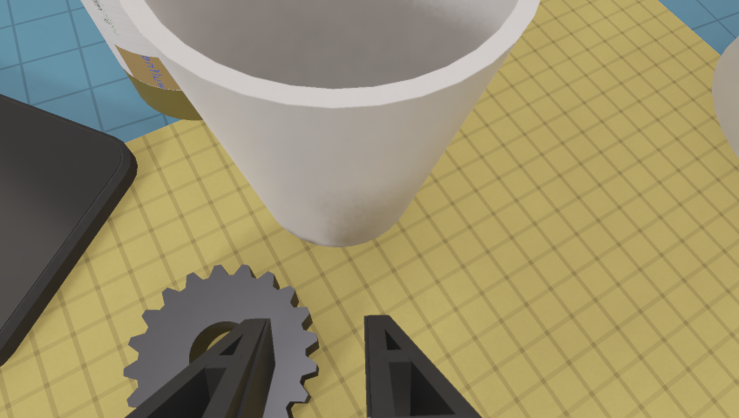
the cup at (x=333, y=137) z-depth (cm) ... 6.6
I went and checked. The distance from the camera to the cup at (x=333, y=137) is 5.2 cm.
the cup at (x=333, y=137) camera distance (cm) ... 5.2
